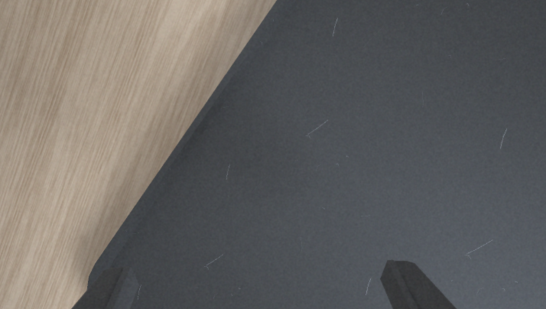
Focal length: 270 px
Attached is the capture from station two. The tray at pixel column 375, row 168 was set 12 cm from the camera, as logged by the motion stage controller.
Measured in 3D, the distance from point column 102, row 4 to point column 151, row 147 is 8.2 cm.
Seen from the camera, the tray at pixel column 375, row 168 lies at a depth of 12 cm.
